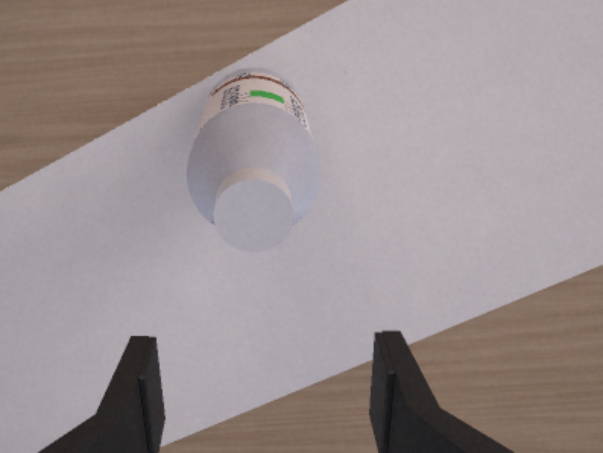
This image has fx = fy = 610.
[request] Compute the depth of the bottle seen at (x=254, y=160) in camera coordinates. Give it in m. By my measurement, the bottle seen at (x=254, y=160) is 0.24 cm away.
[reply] It looks closer to 0.24 metres, so I'd double-check that 0.24 cm.
